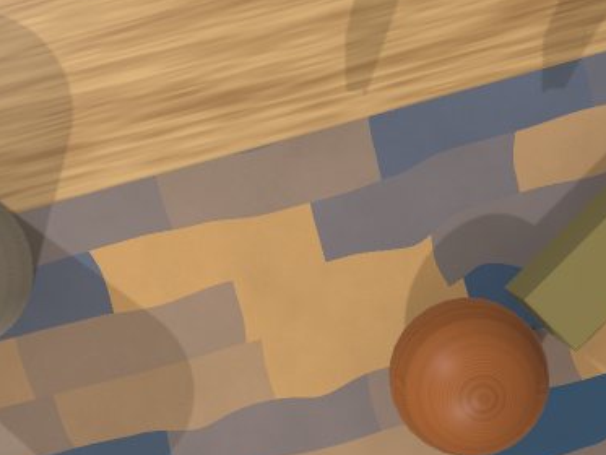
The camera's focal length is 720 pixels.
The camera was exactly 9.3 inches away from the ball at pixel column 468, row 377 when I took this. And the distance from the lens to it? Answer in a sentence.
It's 9.3 inches.
